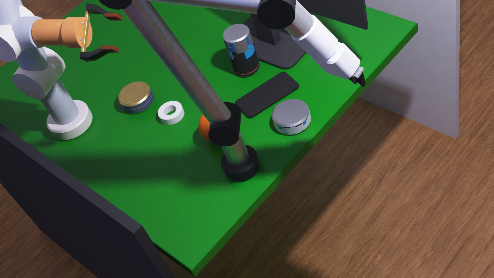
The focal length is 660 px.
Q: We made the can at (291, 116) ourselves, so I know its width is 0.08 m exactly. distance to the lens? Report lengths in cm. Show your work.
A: Physical size ~ 8.0 cm (given)
Endpoints: (273, 121), (309, 112)
Size in pixels = sqrt((309 - 273)**2 + (121 - 112)**2) = 37 px
Depth = focal length * physical size / size in pixels = 660 * 8.0 / 37 = 142.7 cm
